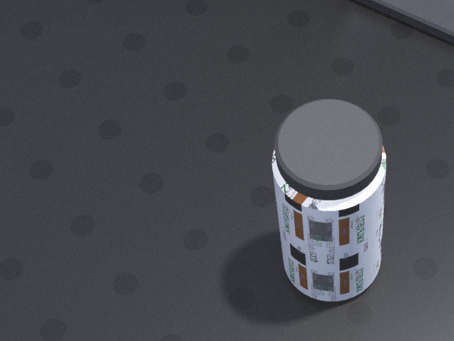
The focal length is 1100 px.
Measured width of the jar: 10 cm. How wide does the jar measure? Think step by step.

Actual span = 10.0 cm (given)
There's nothing to calculate: the width is 10.0 cm.
